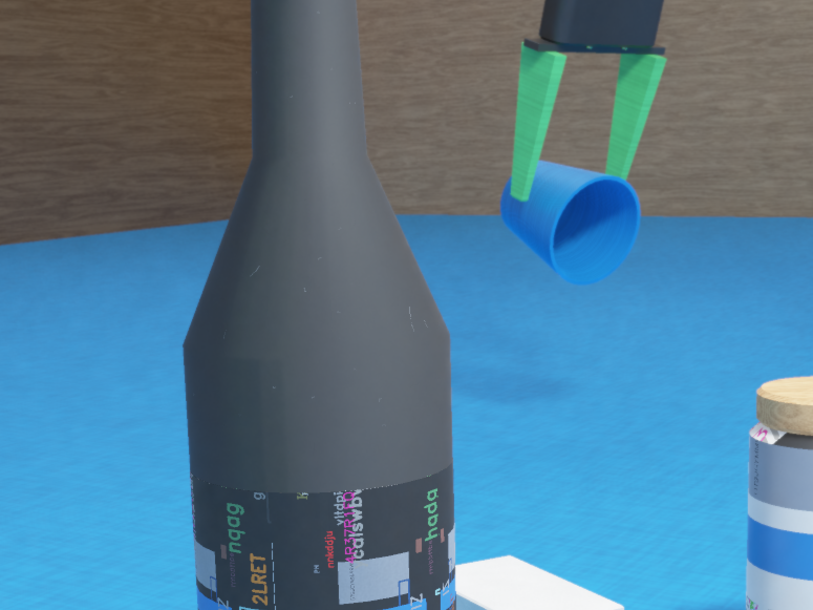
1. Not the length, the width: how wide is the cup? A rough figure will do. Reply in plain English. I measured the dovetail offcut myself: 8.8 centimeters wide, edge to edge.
Roughly 10 centimeters.
